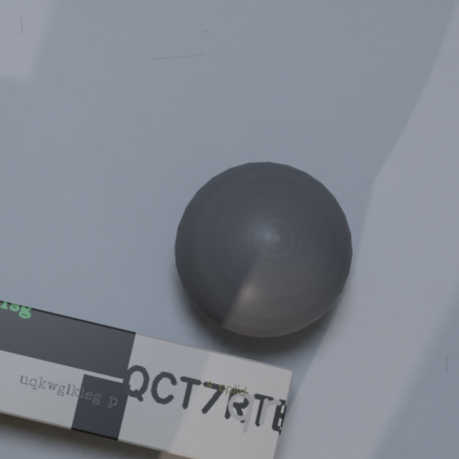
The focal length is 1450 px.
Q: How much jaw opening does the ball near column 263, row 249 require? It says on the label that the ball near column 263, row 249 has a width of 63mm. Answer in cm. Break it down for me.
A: Actual size ~ 6.3 cm (given)
There's nothing to calculate: the width is 6.3 cm.
